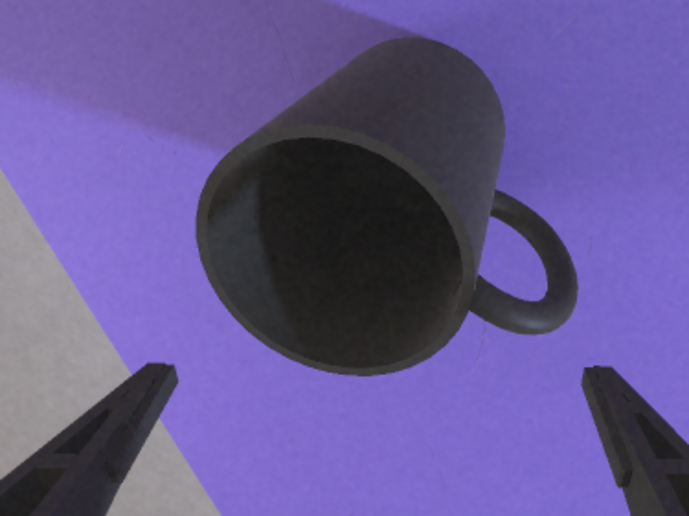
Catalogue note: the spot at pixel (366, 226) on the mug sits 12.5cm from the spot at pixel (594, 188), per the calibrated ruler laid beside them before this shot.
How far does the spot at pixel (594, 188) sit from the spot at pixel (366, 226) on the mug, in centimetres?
12.5 cm, going by the figure you gave.
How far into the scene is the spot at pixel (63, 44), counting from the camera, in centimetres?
The depth is 35.7 cm.
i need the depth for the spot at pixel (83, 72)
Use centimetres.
The camera is 36.2 cm from the spot at pixel (83, 72).
